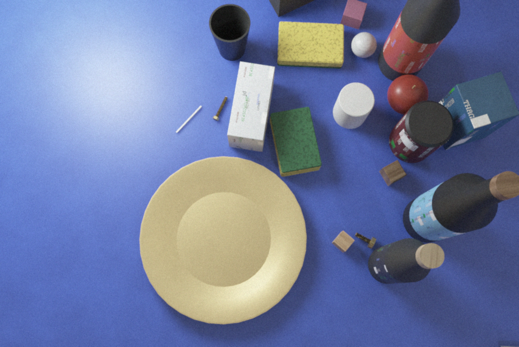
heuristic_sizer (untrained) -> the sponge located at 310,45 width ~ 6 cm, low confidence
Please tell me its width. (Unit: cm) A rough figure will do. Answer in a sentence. The physical width of the sponge located at 310,45 comes out to 8 cm.
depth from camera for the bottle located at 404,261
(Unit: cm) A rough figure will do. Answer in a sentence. The bottle located at 404,261 is at a depth of 71 cm.
